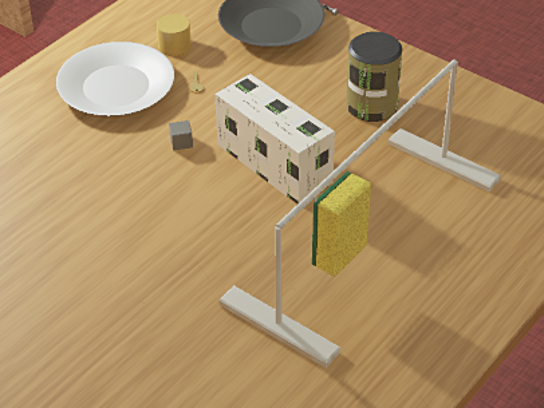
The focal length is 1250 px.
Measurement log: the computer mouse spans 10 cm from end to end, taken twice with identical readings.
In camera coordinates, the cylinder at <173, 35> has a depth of 186 cm.
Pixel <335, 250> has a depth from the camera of 145 cm.
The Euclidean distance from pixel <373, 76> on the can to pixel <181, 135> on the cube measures 28 cm.
